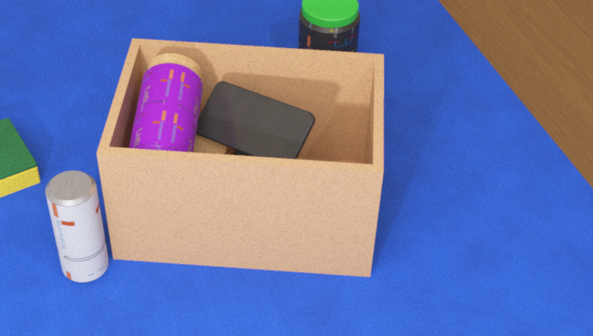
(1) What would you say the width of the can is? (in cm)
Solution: around 5.2cm
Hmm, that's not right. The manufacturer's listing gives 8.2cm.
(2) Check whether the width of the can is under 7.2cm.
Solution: no
